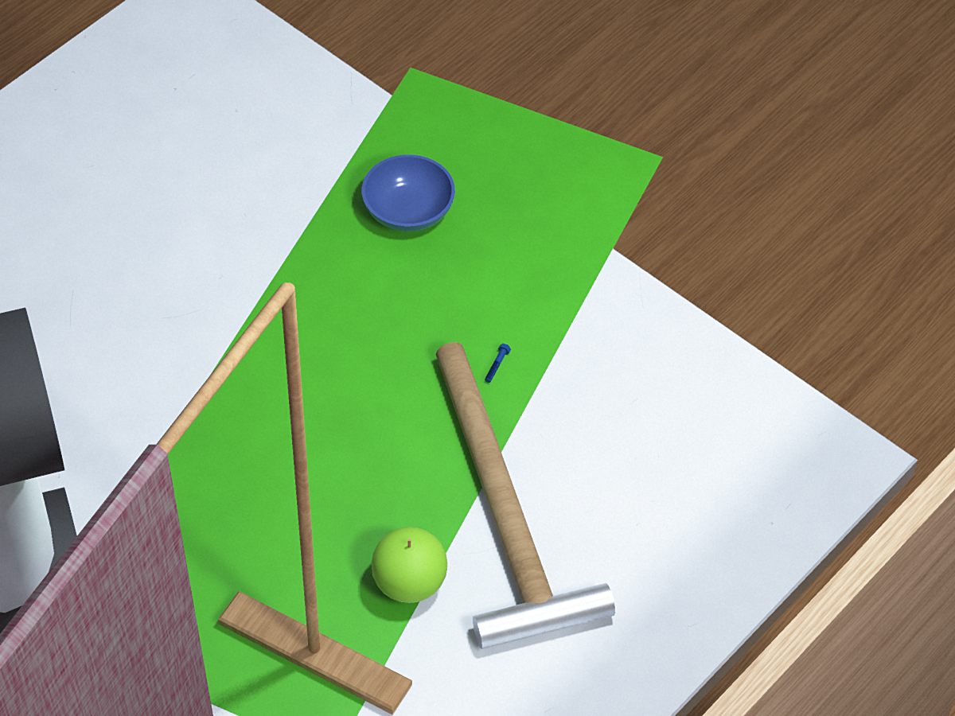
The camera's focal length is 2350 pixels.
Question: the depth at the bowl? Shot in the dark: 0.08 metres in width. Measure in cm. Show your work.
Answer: True size ≈ 8.3 cm
Endpoints: (362, 192), (454, 192)
Size in the image = 454 - 362 = 92 px
Distance = focal length * true size / size in the image = 2350 * 8.3 / 92 = 212.0 cm
